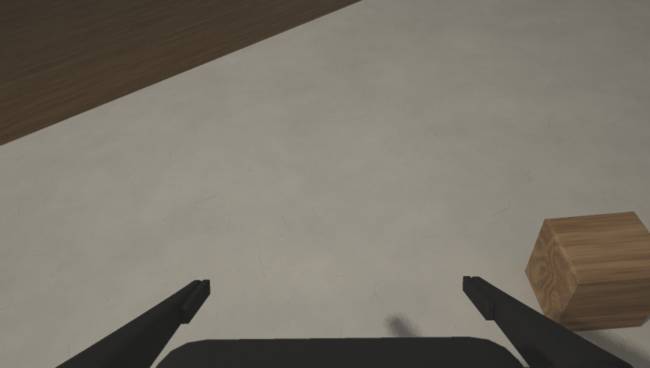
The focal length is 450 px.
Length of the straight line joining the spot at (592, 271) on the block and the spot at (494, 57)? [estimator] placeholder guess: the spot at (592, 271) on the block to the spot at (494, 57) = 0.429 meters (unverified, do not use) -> approx. 0.313 meters
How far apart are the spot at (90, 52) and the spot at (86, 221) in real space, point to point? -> approx. 2.051 meters
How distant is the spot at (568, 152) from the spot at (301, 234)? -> approx. 0.223 meters
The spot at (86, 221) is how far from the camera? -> approx. 0.352 meters
